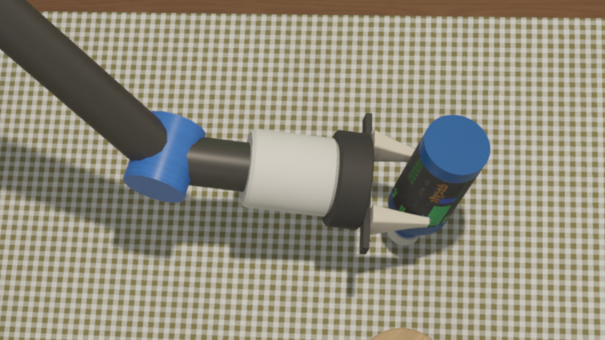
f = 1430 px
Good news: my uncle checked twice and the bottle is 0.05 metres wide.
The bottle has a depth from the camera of 1.09 metres.
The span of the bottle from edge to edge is 0.05 metres.
